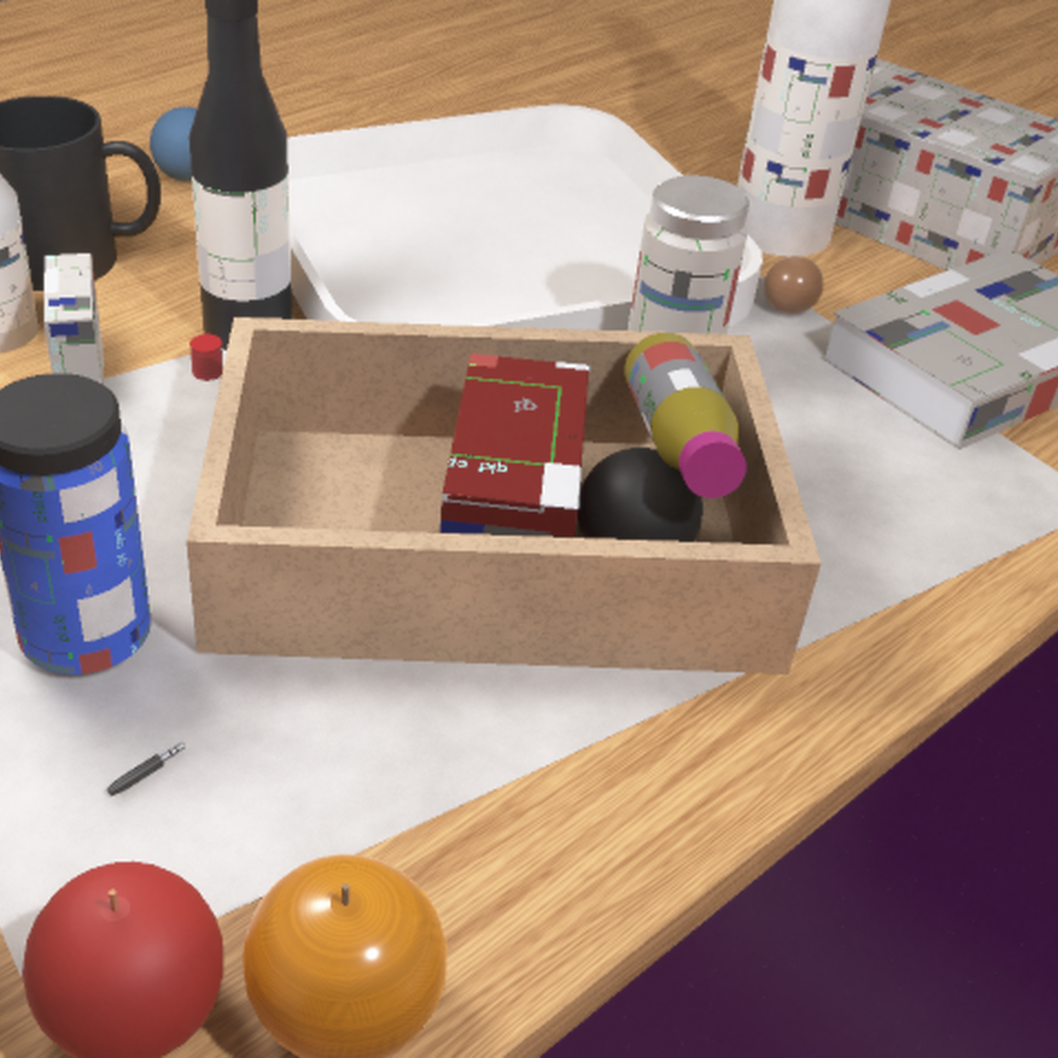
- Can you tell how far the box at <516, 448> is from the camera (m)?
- 0.71 metres or so.
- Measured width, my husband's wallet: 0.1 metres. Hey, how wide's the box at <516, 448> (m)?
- It measures about 0.06 metres.
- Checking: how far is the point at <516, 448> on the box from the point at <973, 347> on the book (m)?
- Approximately 0.36 metres.
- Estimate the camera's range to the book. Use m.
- The book sits about 0.88 metres away.
